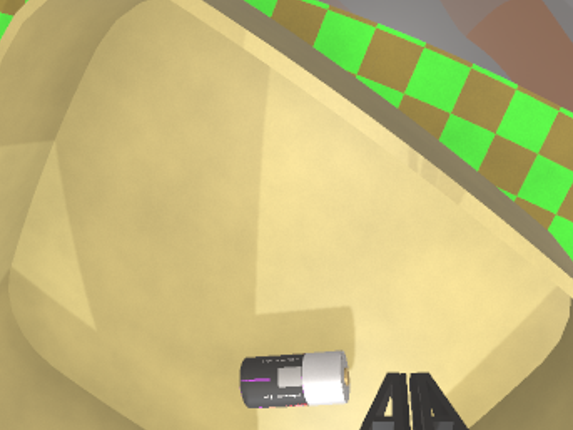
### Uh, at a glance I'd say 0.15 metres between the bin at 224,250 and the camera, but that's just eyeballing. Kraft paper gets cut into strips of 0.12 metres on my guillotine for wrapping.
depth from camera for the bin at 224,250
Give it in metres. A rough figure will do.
The bin at 224,250 sits about 0.24 metres away.

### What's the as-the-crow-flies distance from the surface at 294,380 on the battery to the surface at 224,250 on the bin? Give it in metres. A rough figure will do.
approx 0.07 metres

